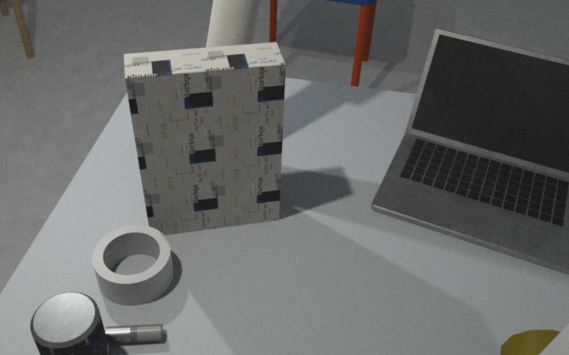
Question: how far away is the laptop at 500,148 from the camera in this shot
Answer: Roughly 107.6 cm from the viewpoint.

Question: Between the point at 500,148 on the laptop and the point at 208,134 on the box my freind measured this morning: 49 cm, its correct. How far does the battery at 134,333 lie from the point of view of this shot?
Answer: That's 72 cm.

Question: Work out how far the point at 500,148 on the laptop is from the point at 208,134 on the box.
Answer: 49 cm, going by the figure you gave.

